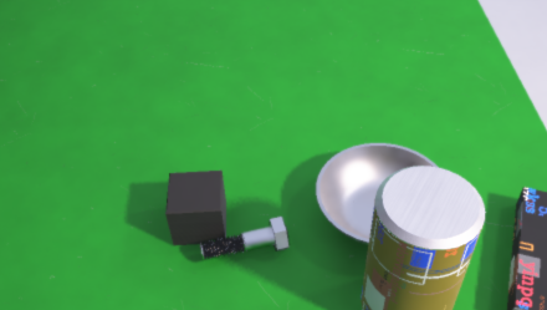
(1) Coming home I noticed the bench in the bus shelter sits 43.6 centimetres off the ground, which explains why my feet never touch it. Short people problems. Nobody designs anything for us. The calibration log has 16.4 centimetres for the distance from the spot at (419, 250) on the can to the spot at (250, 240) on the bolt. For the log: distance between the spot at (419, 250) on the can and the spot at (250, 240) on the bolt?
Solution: 16.4 centimetres
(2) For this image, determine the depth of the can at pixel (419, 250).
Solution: 35.1 centimetres
